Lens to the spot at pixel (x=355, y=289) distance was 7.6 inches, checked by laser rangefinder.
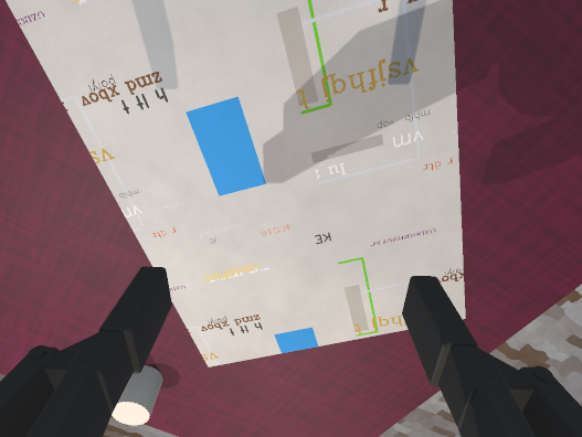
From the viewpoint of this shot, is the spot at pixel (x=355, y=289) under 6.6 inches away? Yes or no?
no
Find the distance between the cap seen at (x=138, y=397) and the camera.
The depth is 7.9 inches.
